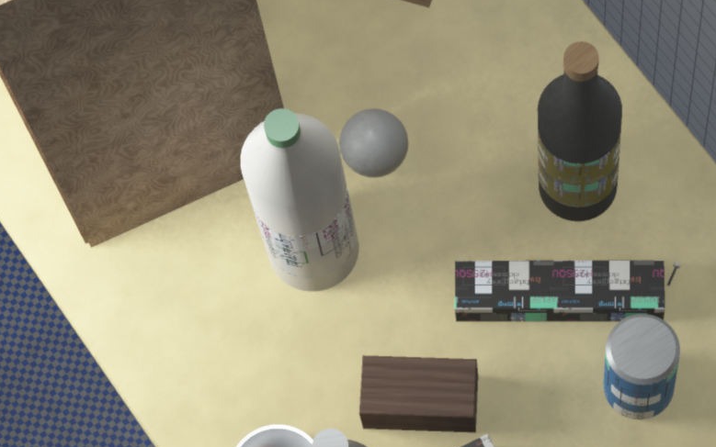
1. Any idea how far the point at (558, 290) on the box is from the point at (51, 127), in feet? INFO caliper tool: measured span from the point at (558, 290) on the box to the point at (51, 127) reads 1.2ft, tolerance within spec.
1.2ft
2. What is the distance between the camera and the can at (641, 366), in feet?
~5.3ft
